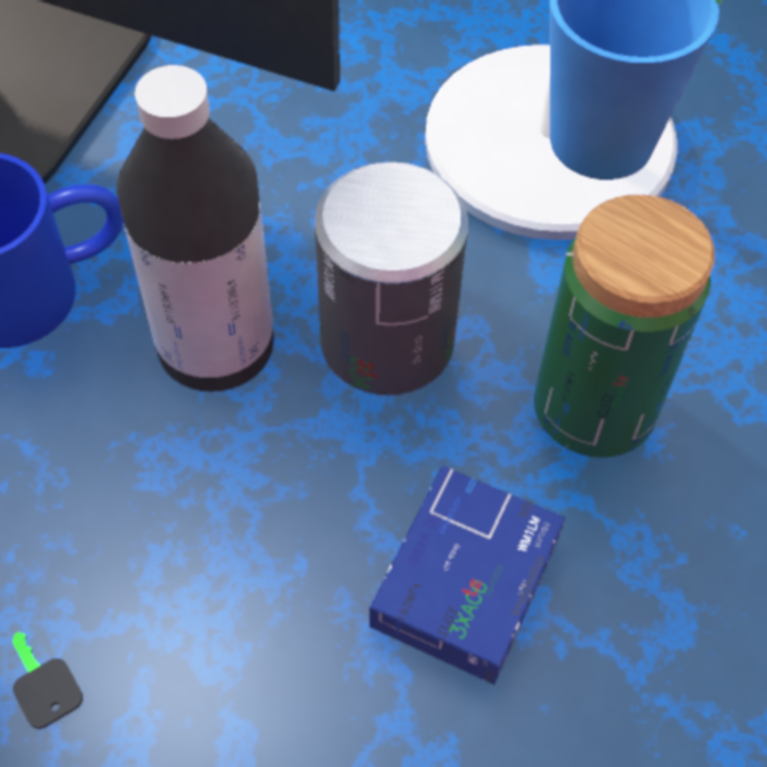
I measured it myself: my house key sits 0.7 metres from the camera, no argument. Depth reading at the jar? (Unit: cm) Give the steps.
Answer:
Physical size ≈ 6.3 cm
Opposite edges: (556, 299), (685, 351)
Apparent size = √((685 - 556)² + (351 - 299)²) = 139 px
Focal length ≈ 1230 px
Depth = focal length × physical size / apparent size = 1230 × 6.3 / 139 = 55.7 cm
